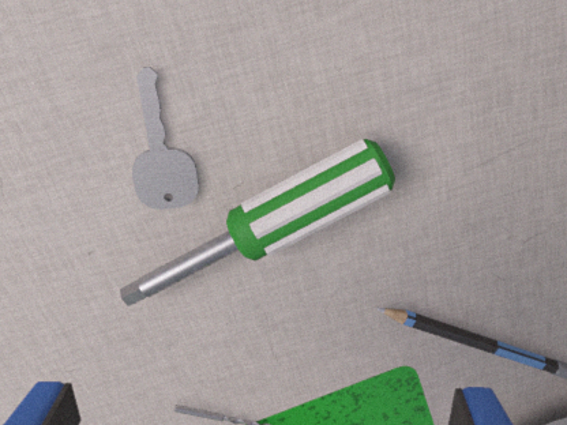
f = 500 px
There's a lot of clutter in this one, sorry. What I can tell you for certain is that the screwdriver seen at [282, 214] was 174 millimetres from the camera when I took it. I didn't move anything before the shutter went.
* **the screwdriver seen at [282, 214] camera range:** 174 millimetres
